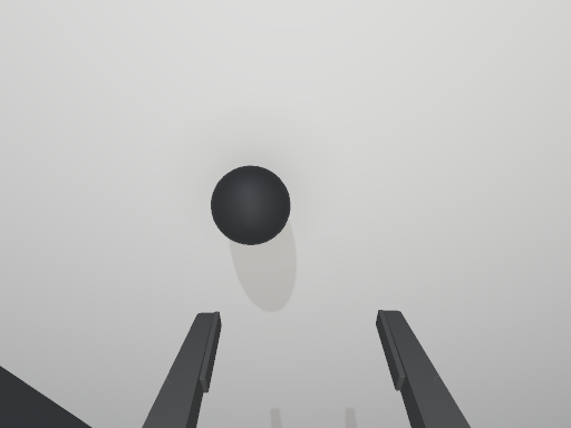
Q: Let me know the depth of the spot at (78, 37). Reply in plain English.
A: Depth: 162 mm.
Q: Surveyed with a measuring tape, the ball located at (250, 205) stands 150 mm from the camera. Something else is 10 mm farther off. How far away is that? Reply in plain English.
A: It works out to 160 mm.
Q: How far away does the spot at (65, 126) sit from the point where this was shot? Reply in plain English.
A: Depth: 169 mm.
